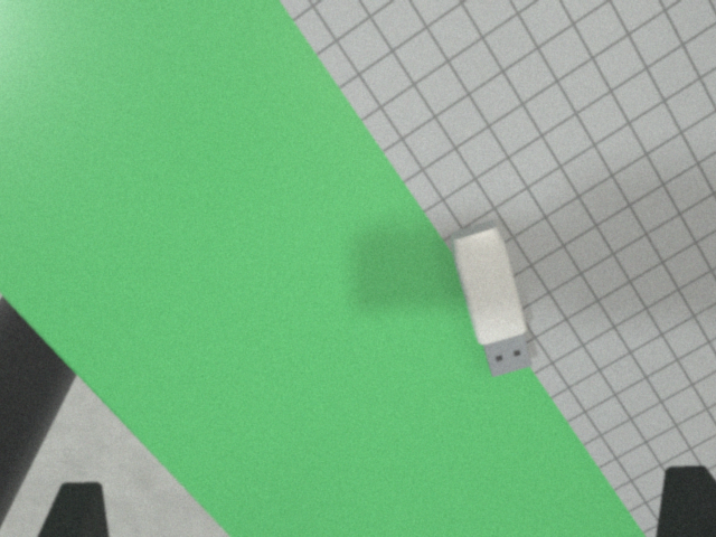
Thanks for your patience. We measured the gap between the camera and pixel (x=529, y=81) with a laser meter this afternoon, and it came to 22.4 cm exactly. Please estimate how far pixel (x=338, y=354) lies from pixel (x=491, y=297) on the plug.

4.8 cm.

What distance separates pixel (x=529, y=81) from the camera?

22.4 cm.

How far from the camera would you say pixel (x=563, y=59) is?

22.2 cm.

